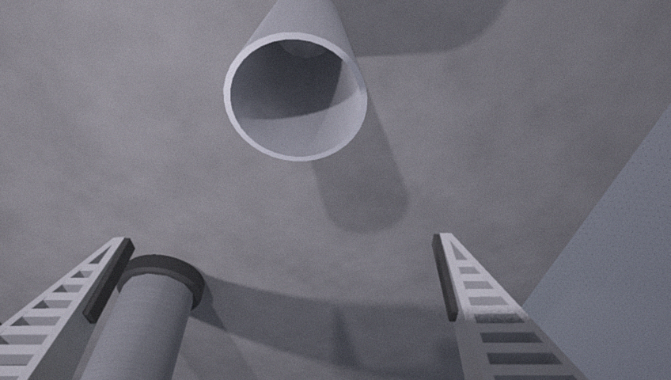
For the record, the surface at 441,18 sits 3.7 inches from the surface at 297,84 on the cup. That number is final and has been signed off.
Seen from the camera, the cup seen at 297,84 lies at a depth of 8.9 inches.
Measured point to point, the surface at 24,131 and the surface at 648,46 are 16.3 inches apart.
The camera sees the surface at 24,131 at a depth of 11.2 inches.
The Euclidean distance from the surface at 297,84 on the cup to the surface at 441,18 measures 3.7 inches.
